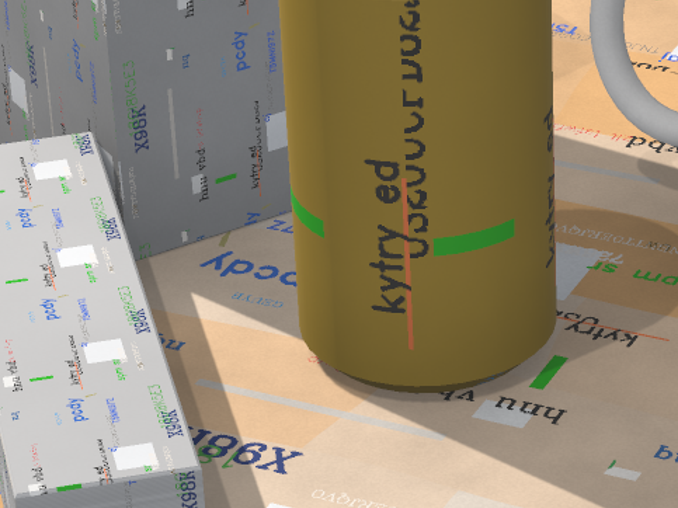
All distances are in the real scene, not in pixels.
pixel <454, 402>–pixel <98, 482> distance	131mm
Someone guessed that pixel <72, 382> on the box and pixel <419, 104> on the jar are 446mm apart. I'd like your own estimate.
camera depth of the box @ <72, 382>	834mm
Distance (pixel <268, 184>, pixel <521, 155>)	132mm
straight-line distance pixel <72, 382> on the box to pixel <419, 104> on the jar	113mm
